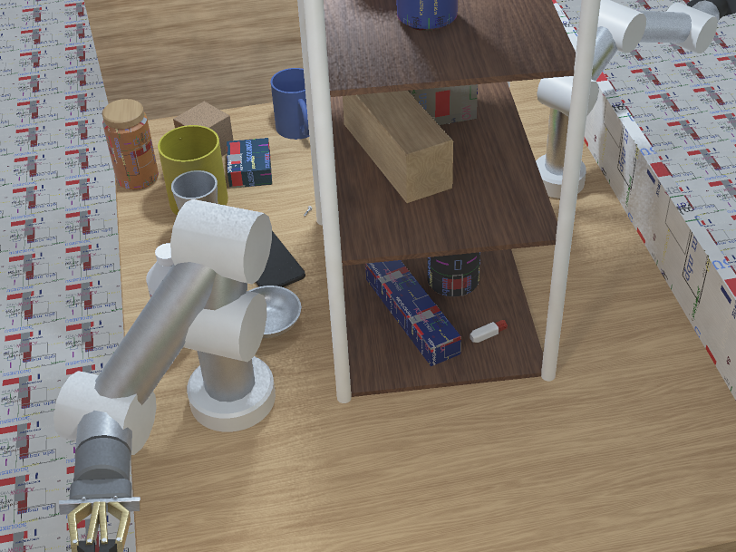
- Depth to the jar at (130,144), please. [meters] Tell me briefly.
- The z-distance from the camera to the jar at (130,144) is 1.7 meters.
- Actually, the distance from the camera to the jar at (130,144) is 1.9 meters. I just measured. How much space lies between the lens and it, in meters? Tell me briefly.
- Seen from the camera, the jar at (130,144) lies at a depth of 1.9 meters.
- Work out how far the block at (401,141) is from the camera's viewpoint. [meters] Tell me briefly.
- Relative to the camera, the block at (401,141) sits at a depth of 1.46 meters.
